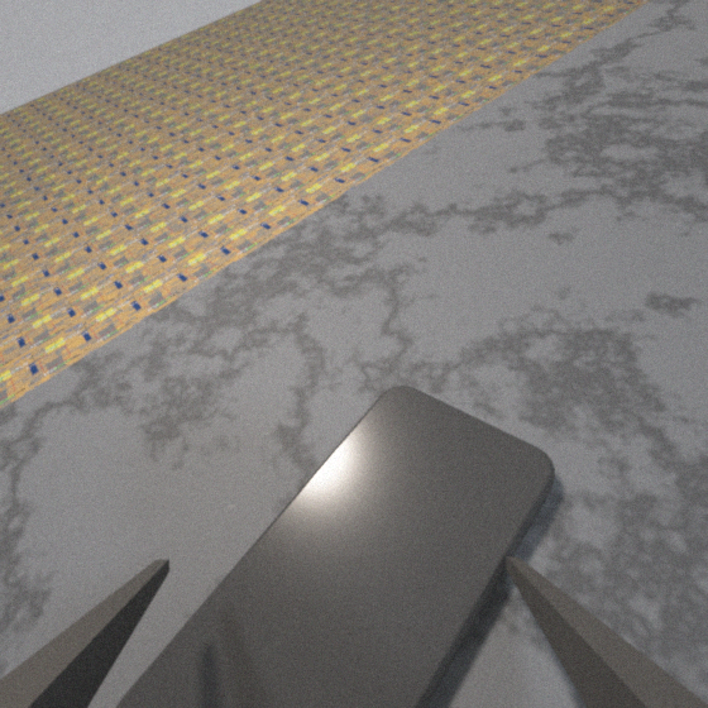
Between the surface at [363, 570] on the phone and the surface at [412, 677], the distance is 1.3 inches.
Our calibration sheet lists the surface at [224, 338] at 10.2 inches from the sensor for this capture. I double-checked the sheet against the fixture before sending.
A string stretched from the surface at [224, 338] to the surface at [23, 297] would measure 73.8 inches.
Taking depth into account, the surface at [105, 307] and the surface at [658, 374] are 67 inches apart.
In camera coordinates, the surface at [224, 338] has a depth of 10.2 inches.
